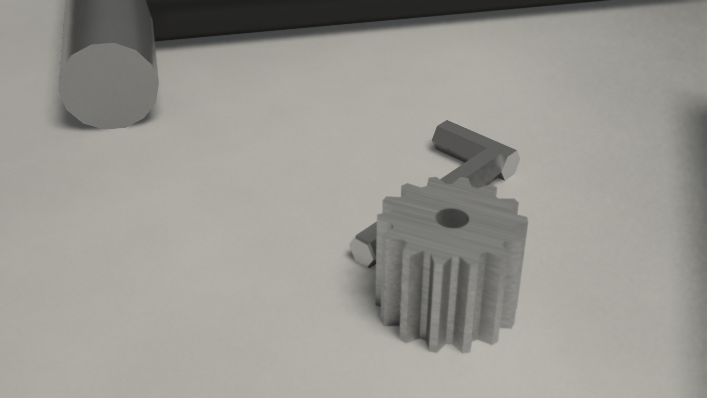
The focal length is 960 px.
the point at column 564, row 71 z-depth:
30.1 cm.
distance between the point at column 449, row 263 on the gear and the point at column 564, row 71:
13.3 cm.
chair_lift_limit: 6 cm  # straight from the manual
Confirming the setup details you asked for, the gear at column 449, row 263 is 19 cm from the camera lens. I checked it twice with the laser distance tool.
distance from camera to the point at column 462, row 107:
28.6 cm.
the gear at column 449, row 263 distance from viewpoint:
19 cm.
